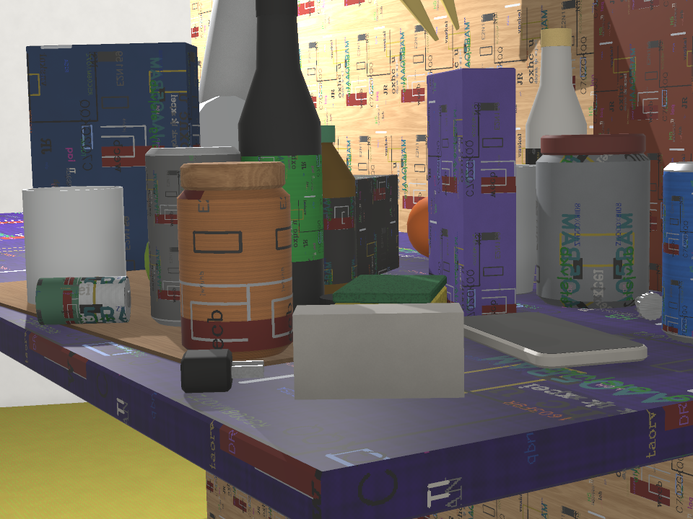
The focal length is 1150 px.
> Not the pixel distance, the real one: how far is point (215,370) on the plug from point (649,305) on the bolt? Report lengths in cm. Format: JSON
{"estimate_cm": 34.4}
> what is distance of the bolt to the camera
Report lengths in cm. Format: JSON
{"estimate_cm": 78.9}
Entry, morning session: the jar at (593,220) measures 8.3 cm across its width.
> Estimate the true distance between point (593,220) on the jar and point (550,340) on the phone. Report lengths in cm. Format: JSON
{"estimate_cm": 20.1}
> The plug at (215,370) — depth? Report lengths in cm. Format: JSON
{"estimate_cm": 58.8}
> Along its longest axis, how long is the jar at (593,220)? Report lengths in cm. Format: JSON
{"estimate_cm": 12.8}
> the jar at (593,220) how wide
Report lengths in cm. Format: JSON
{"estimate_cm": 8.3}
